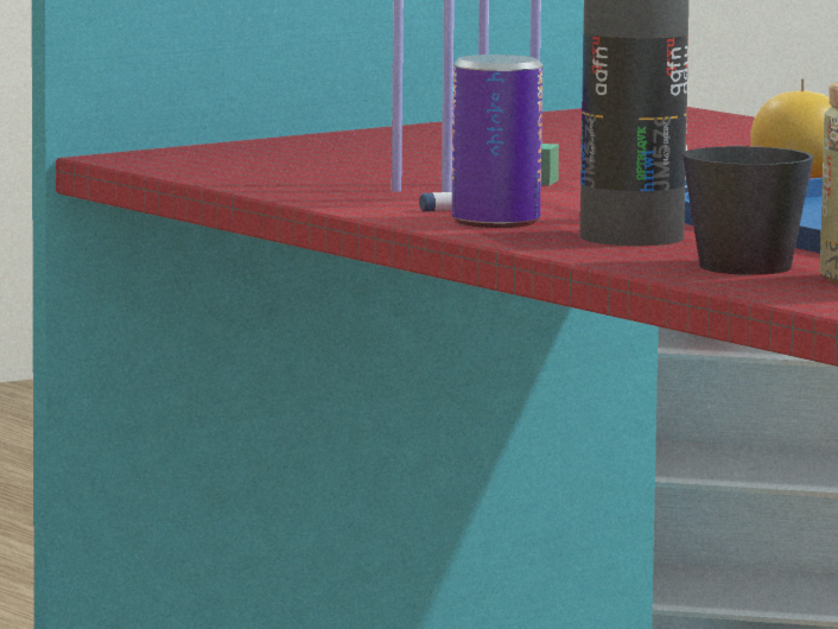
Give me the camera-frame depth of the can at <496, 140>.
2.64 m.
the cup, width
0.08 m.
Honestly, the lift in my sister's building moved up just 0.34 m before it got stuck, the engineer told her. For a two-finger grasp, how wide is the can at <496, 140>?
0.06 m.
